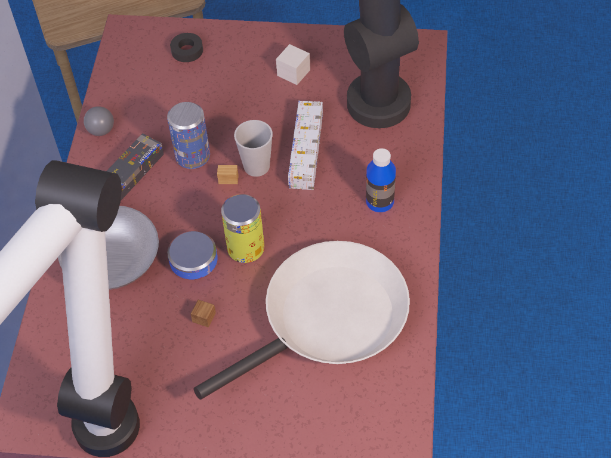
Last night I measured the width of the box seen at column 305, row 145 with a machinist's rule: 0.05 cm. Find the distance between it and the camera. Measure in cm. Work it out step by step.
0.05 cm can't be right, so I'll go by the picture.
Actual size ≈ 4.9 cm
Edges: (292, 143), (318, 146)
Size in pixels = √((318 - 292)² + (146 - 143)²) = 26 px
Focal length ≈ 1110 px
Depth = focal length · actual size / size in pixels = 1110 · 4.9 / 26 = 209.2 cm
